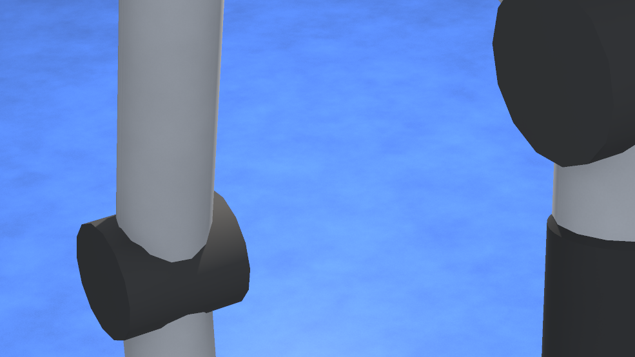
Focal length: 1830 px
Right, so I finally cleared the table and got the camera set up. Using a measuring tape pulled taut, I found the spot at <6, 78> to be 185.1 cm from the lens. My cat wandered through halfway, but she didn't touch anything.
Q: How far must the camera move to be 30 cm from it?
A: 155.1 cm
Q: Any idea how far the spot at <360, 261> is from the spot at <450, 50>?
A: 44.8 cm
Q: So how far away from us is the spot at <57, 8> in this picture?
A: 202 cm
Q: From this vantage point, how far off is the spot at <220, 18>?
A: 100.6 cm
